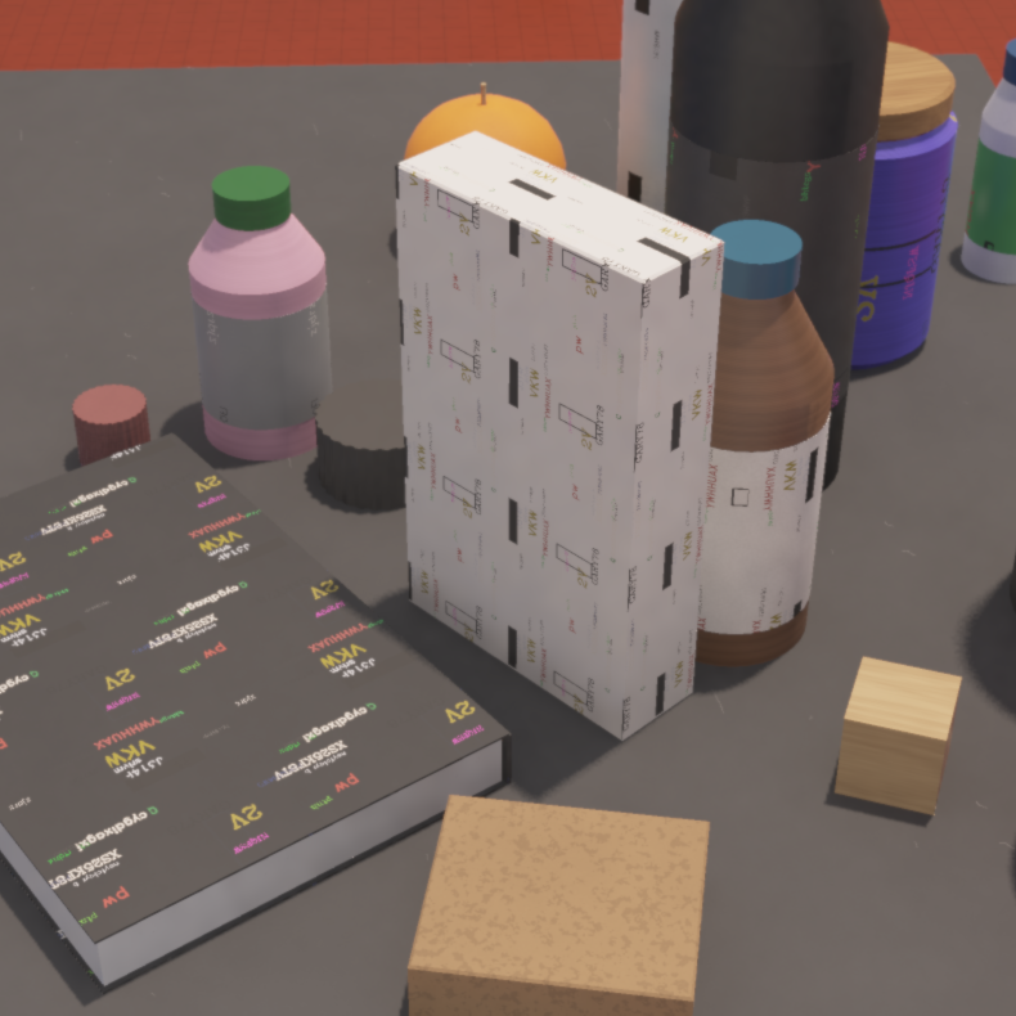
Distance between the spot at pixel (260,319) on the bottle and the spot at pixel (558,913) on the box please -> About 11.6 in.
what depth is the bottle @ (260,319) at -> Around 31.3 in.
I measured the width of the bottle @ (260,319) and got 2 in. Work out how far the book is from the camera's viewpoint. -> That's 26.1 in.
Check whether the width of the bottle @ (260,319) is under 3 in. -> yes
